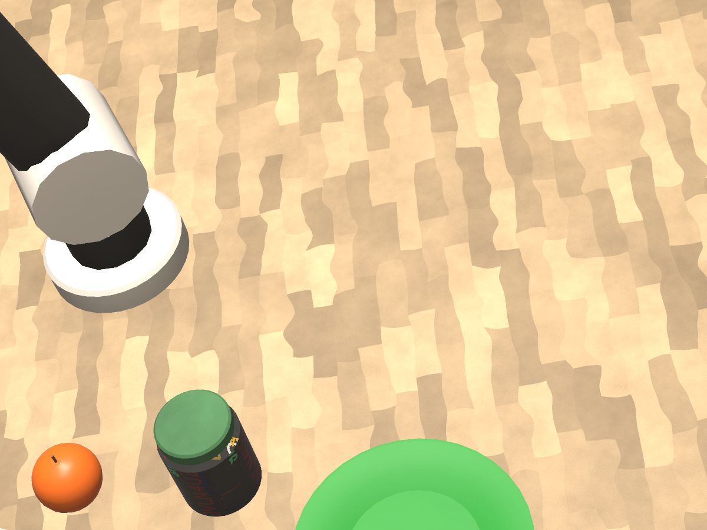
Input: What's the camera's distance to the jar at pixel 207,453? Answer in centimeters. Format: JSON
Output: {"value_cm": 112.6}
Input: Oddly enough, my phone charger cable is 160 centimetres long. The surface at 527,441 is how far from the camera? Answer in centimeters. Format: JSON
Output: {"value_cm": 119.2}
